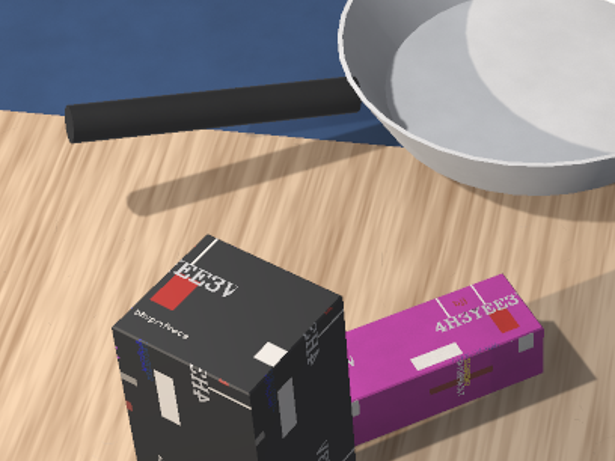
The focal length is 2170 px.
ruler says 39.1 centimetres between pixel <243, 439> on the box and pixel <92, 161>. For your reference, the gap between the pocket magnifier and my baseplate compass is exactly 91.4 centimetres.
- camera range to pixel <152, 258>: 118.9 centimetres.
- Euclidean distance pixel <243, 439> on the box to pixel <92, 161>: 39.1 centimetres.
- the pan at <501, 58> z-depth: 128.7 centimetres.
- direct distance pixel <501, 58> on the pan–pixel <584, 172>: 13.9 centimetres.
